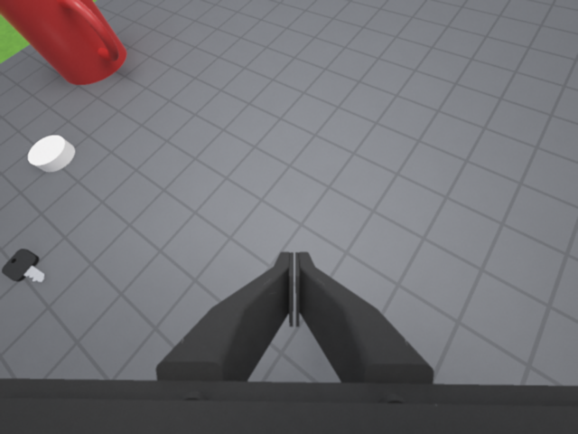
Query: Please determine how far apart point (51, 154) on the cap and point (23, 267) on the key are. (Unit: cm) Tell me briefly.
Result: Somewhere around 10.4cm.
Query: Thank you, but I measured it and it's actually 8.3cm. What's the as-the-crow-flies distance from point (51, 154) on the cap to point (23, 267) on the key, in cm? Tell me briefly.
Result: It comes to 8.3cm.
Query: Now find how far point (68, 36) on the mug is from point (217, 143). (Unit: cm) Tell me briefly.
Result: It comes to 14.9cm.
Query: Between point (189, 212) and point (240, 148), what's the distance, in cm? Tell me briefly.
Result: I get 5.8cm.
